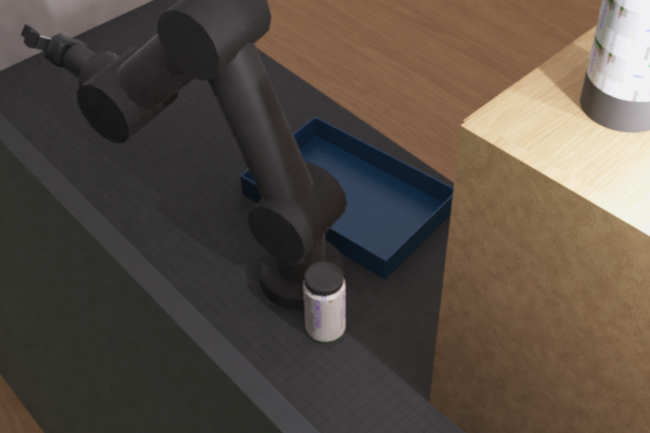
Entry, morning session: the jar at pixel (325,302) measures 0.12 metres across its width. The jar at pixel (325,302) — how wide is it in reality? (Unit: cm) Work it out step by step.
True span = 12.0 cm (your figure)
No estimate is needed, so the answer is 12.0 cm.
